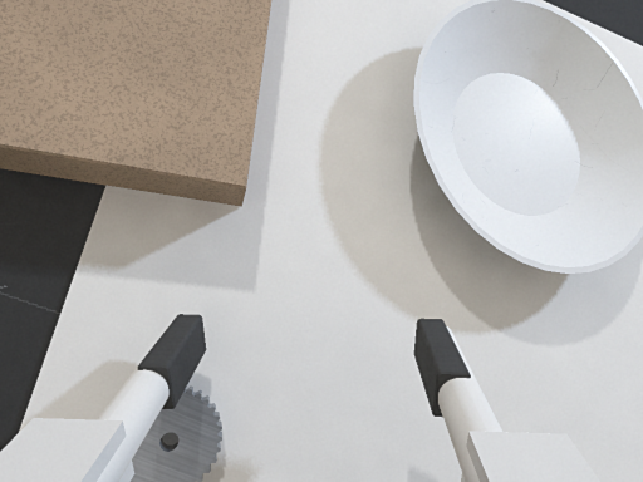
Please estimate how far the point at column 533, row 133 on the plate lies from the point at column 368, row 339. 0.155 meters
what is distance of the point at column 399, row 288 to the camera 0.183 meters
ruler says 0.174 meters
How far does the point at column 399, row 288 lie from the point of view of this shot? 0.174 meters
